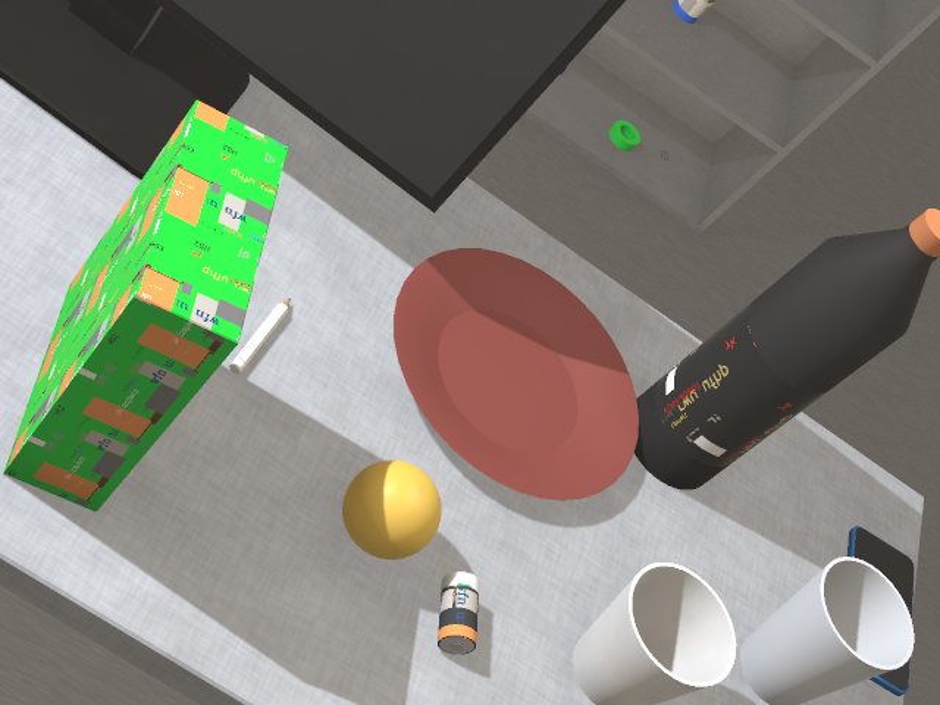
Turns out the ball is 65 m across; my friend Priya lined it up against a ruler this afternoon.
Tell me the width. About 65 mm, going by the photo. Is 65 m a typo?
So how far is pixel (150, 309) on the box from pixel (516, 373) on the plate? 468 mm
